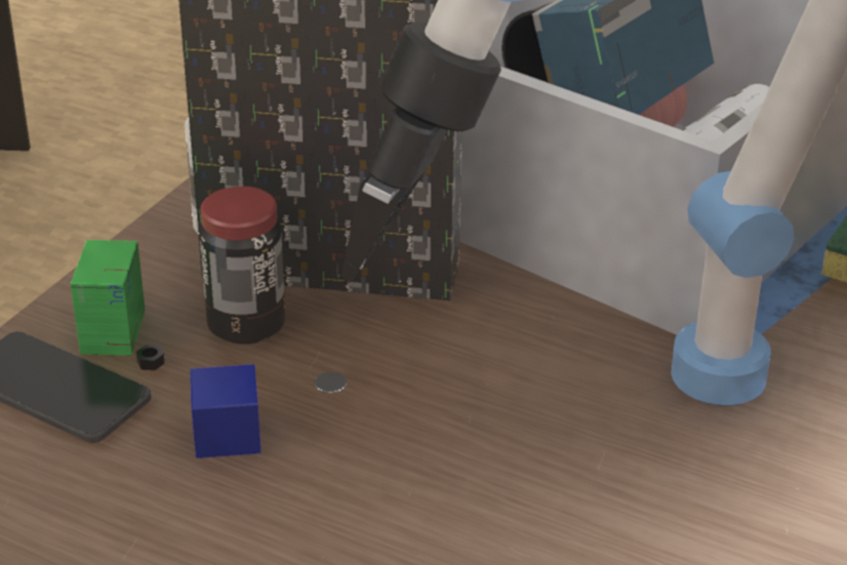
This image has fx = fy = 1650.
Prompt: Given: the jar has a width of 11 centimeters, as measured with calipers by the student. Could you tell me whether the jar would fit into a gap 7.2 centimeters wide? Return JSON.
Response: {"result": false}

